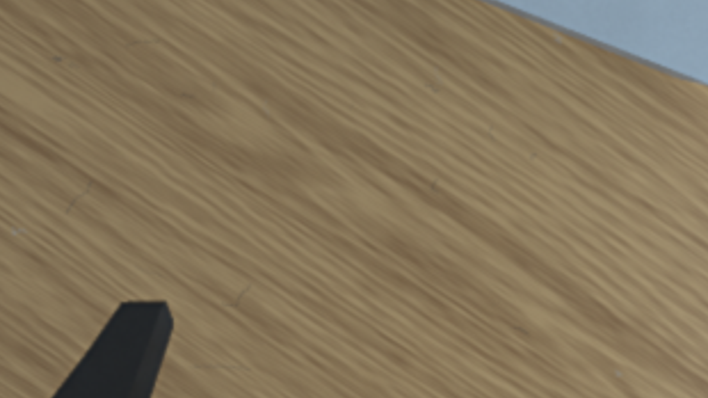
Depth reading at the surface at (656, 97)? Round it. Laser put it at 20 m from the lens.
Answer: It looks closer to 20 cm, so I'd double-check that 20 m.
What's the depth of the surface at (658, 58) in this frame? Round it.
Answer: approximately 16 cm
